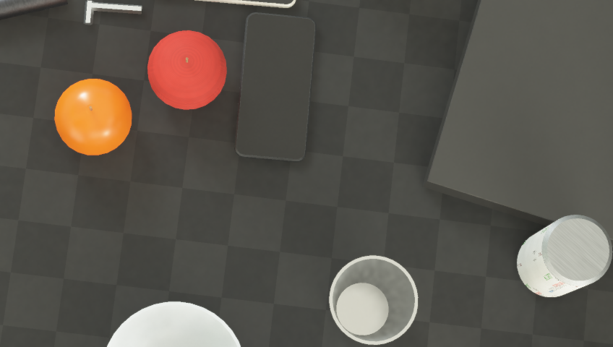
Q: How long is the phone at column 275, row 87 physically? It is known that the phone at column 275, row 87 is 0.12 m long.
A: 0.12 m.
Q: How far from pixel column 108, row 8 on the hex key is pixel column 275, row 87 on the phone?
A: 0.15 m.
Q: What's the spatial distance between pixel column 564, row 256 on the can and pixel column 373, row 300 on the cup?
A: 0.17 m.
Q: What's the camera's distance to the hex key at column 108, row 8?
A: 1.27 m.
